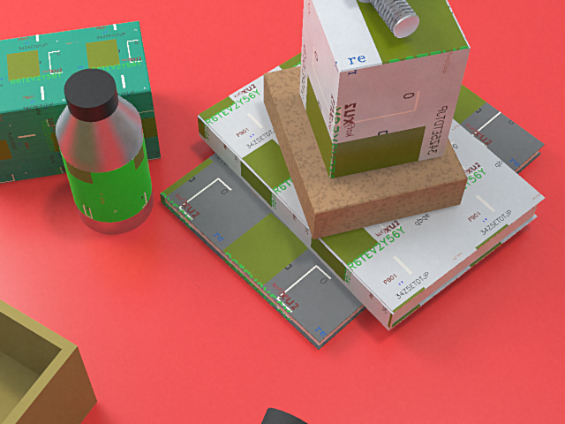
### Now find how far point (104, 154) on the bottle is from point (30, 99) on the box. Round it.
Approximately 3 inches

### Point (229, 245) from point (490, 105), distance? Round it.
Approximately 9 inches

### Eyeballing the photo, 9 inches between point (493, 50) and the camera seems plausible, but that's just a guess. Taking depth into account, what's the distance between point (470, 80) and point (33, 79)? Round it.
Approximately 12 inches

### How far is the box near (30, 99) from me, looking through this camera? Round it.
Approximately 24 inches

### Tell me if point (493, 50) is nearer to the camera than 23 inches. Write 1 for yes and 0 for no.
0

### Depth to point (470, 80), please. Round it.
Approximately 29 inches

